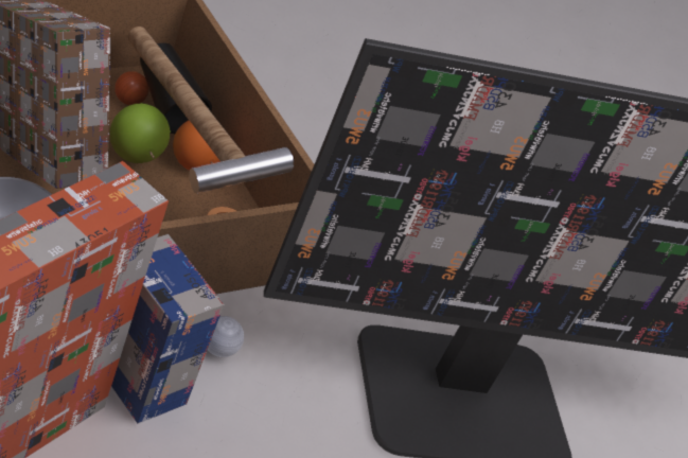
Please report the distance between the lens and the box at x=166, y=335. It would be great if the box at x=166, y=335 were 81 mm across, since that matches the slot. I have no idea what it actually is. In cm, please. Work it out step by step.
Actual size ~ 7.7 cm
Edges: (131, 322), (207, 346)
Size in the image = sqrt((207 - 131)**2 + (346 - 322)**2) = 80 px
Focal length ~ 1270 px
Depth = focal length * actual size / size in the image = 1270 * 7.7 / 80 = 122.2 cm
